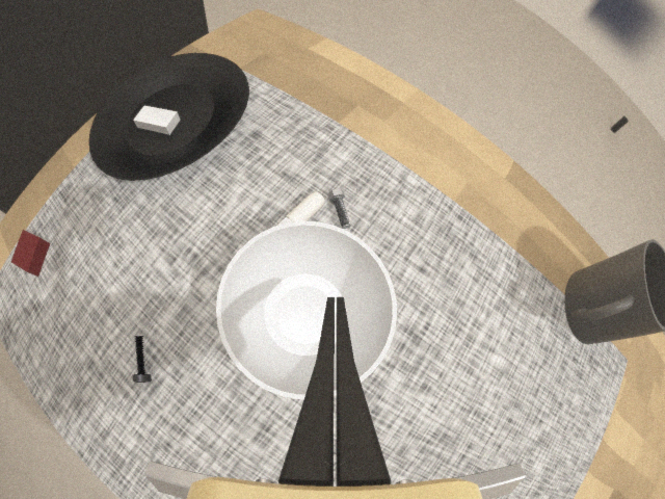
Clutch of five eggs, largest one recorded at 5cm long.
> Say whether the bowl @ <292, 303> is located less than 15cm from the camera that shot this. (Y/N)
N
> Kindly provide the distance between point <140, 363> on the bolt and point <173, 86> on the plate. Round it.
roughly 29cm
